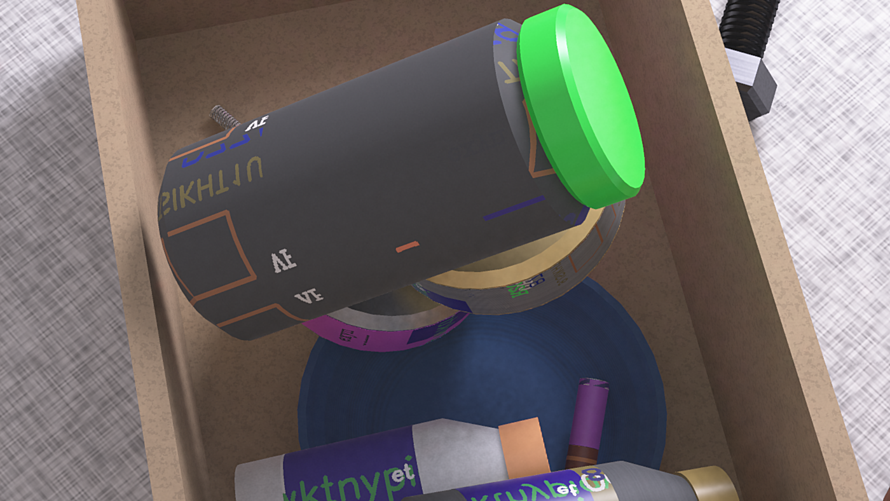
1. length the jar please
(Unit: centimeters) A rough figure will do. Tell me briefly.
About 14 centimeters, I think.
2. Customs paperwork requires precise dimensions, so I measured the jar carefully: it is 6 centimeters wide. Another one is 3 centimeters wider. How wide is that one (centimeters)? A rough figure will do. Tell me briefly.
Going by the figure you gave, it's 9 centimeters.
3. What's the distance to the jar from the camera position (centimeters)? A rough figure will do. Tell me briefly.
The camera is 51 centimeters from the jar.
